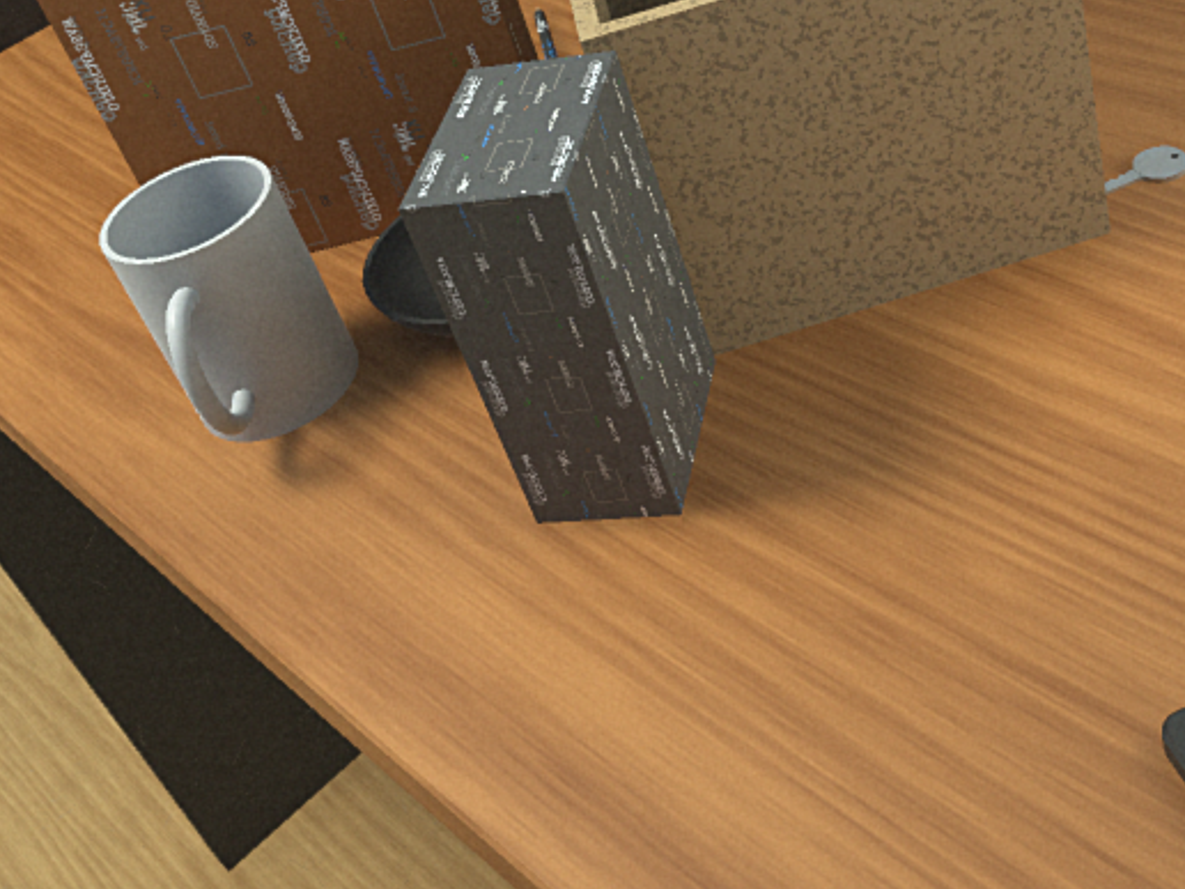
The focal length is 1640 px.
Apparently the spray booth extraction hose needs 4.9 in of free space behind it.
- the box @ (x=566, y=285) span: 7 in
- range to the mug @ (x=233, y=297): 28 in
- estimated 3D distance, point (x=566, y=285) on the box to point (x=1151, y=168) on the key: 12 in
